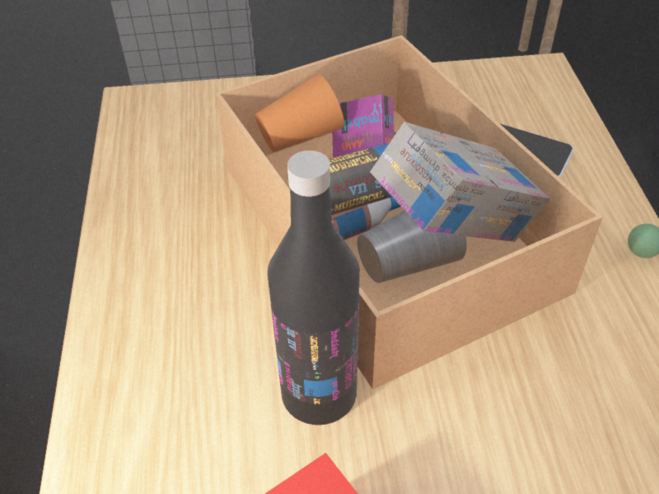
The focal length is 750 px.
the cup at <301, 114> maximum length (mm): 94
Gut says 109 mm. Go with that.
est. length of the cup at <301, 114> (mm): 94
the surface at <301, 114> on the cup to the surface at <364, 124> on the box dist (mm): 83
